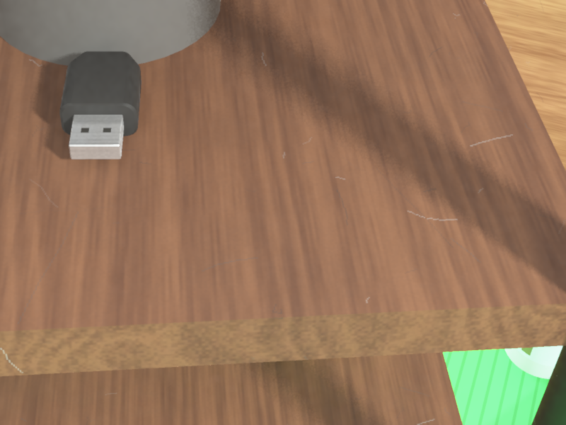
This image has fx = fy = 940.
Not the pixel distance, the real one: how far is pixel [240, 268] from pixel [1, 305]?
That's roughly 5.1 centimeters.
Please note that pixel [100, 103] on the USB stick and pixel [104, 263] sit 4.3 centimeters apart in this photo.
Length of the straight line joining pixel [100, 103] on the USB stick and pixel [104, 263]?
Straight line: 4.3 centimeters.
